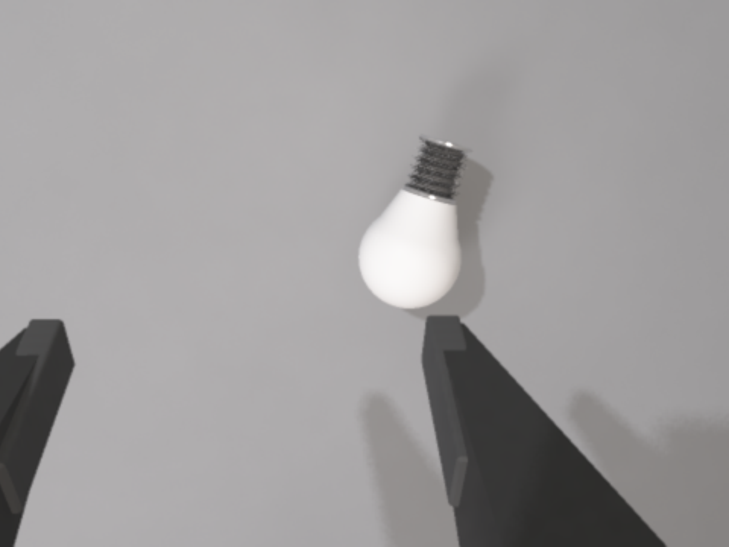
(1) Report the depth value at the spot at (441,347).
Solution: 0.113 m
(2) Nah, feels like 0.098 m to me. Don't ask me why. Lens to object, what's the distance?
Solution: 0.113 m
